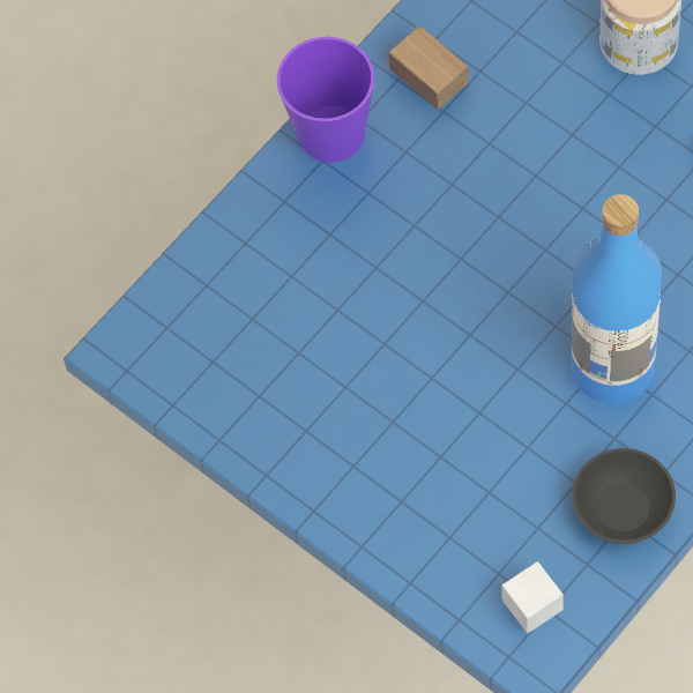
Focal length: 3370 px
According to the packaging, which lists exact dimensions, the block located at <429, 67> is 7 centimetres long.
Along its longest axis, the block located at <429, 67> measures 7 centimetres.
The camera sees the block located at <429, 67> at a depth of 312 centimetres.
